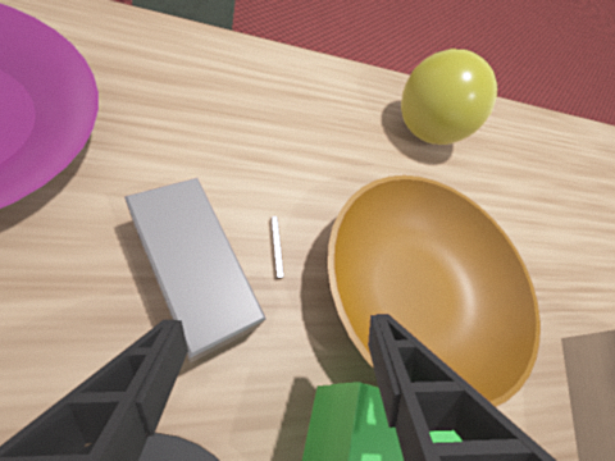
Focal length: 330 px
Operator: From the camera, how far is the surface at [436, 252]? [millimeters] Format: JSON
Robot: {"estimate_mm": 217}
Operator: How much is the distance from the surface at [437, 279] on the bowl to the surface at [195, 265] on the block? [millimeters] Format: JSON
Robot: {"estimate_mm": 146}
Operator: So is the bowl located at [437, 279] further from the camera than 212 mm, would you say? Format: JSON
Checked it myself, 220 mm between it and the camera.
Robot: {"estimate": true}
